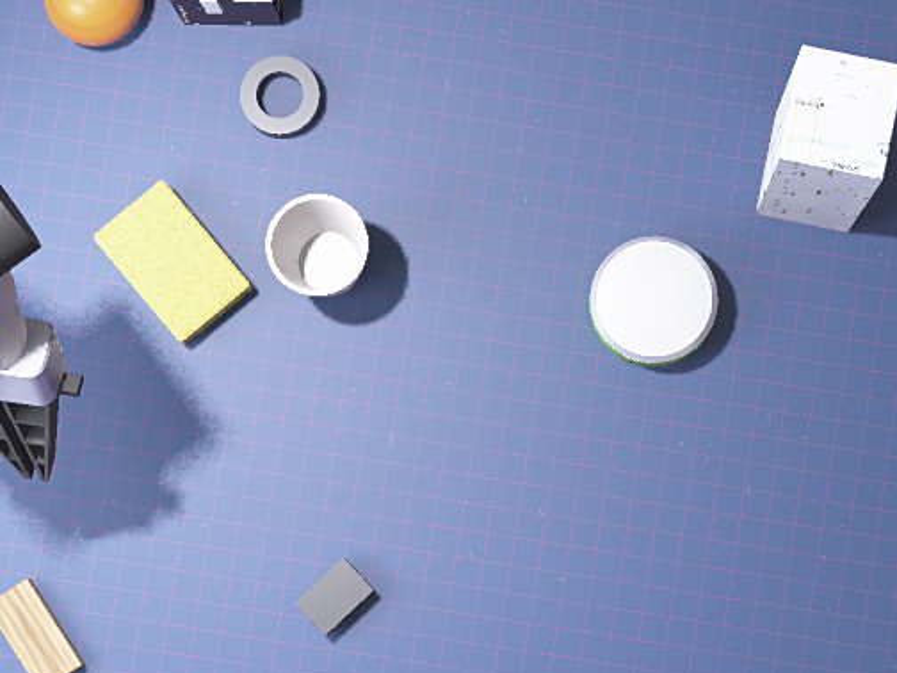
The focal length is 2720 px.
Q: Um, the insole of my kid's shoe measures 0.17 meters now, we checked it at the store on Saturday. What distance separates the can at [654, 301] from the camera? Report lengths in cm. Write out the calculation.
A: True size ≈ 8.4 cm
Edge pixels: (589, 301), (716, 301)
Size in the image = 716 - 589 = 127 px
Depth = focal length · true size / size in the image = 2720 · 8.4 / 127 = 179.9 cm
